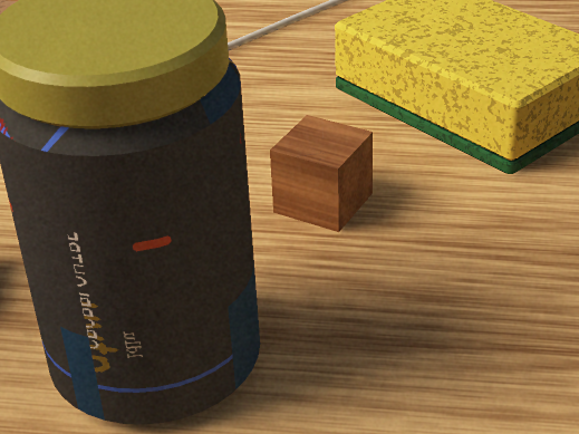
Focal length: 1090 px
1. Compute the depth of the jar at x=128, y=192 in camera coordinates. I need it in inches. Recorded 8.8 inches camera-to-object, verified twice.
I'll go with the given 8.8 inches.
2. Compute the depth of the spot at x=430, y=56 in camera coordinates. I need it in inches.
It's 14.3 inches away.
